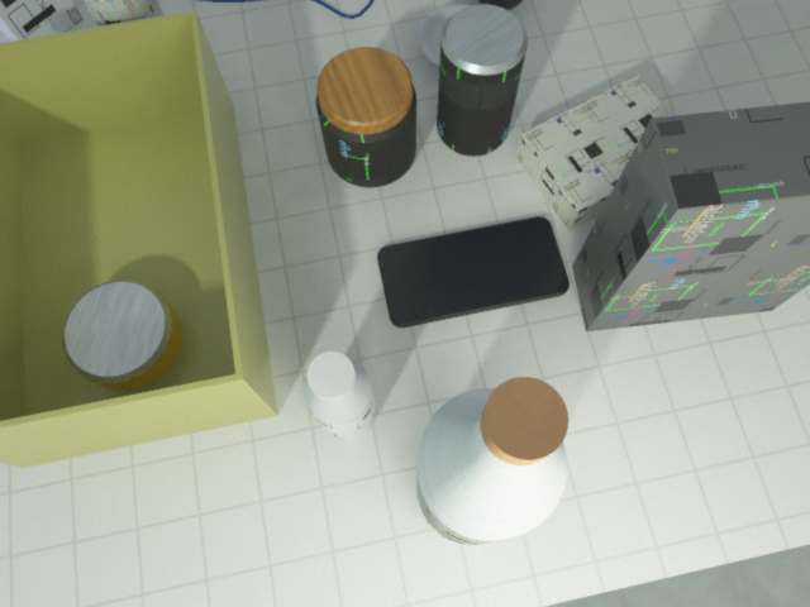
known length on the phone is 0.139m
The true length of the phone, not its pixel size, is 0.139m.
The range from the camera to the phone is 0.537m.
